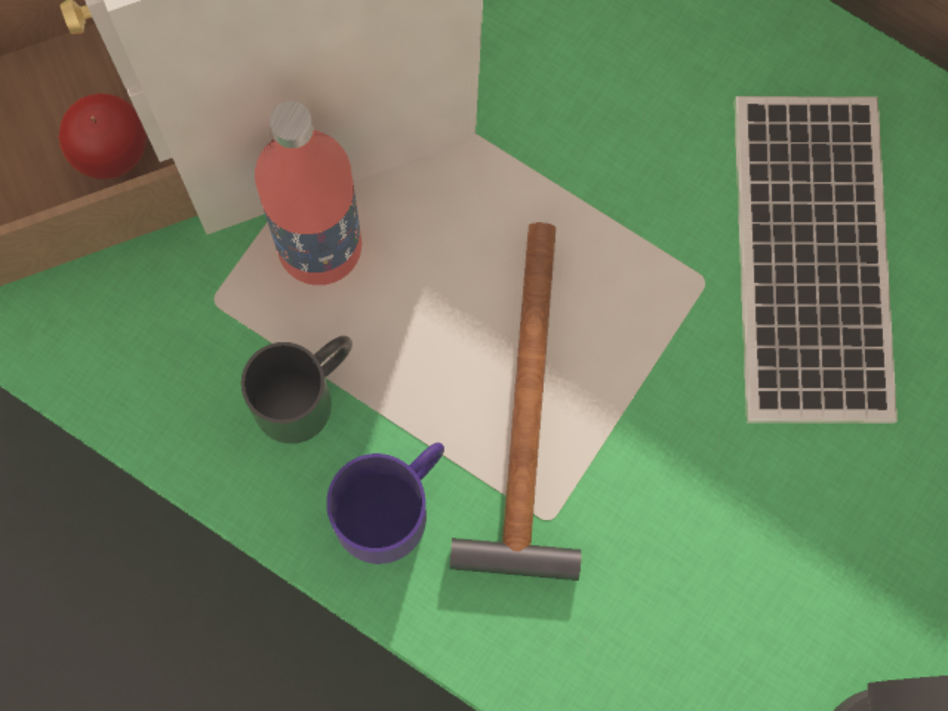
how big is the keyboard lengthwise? 0.3 m
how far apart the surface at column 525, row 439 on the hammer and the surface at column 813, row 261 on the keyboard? 0.31 m
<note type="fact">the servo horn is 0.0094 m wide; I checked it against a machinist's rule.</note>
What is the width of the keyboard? 0.13 m
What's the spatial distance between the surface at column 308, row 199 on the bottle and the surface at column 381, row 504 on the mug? 0.29 m
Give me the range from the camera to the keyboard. 1.5 m
